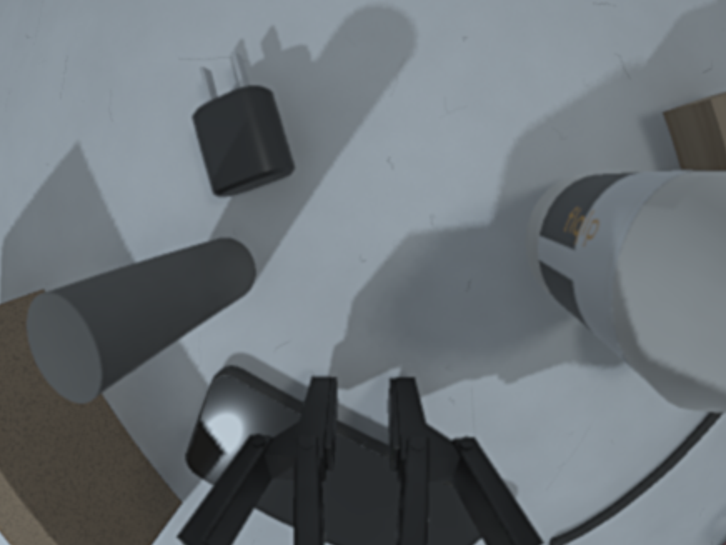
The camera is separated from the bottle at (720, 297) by 41mm.
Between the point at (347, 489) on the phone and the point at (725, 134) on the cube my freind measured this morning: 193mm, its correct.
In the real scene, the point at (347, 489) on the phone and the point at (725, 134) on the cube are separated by 193mm, point to point.
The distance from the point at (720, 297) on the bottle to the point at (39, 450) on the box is 219mm.
